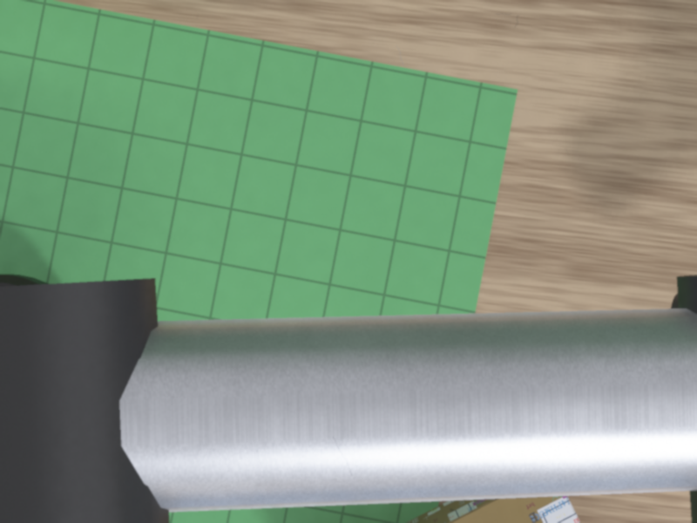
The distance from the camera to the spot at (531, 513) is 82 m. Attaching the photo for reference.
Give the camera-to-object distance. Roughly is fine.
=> That 82 m doesn't fit this picture. I'd estimate 82 cm.
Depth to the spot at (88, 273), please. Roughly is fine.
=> 88 cm
